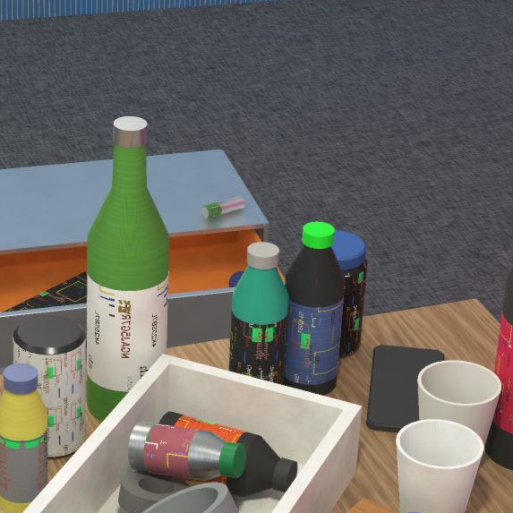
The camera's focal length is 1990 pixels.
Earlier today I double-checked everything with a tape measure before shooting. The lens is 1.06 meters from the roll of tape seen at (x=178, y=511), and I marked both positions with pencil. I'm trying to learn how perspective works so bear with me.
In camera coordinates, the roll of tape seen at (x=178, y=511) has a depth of 1.06 meters.
